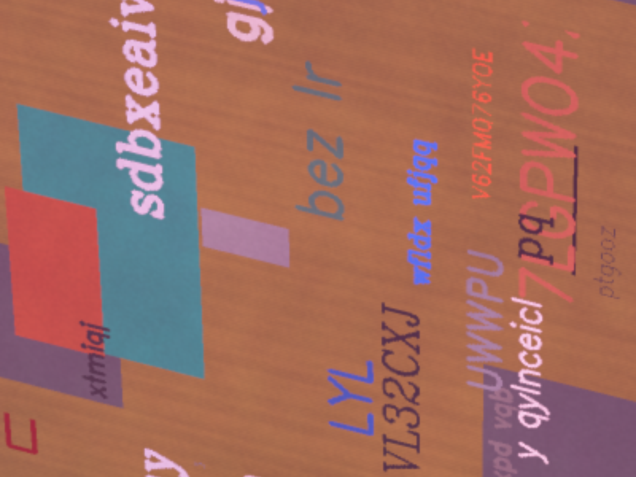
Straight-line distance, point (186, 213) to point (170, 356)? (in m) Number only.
0.031
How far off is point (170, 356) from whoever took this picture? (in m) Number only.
0.839
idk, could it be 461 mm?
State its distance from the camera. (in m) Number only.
0.839
